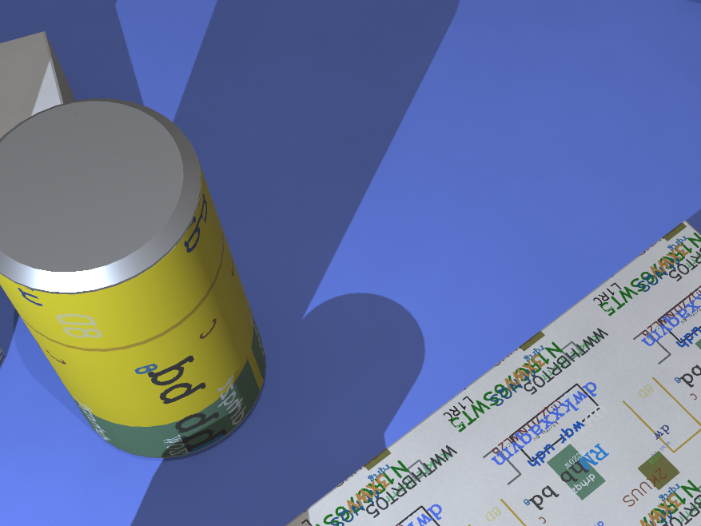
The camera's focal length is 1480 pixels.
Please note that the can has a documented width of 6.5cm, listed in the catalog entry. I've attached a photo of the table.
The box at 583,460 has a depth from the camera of 46.9cm.
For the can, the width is 6.5cm.
